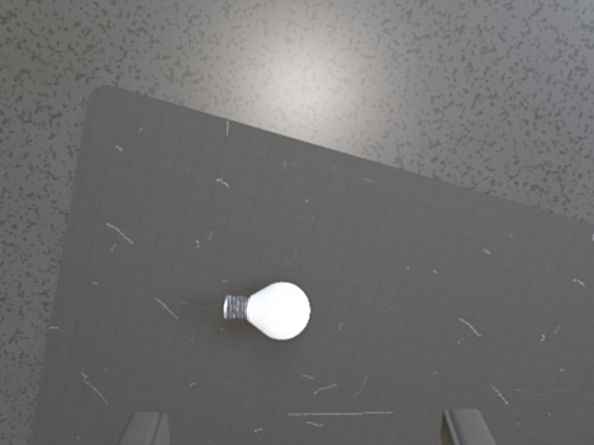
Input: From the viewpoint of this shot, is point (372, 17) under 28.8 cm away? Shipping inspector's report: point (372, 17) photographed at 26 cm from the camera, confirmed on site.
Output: yep
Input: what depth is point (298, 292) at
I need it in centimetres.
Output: 29.9
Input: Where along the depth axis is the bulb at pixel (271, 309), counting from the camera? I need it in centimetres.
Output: 29.1
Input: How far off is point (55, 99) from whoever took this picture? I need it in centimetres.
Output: 28
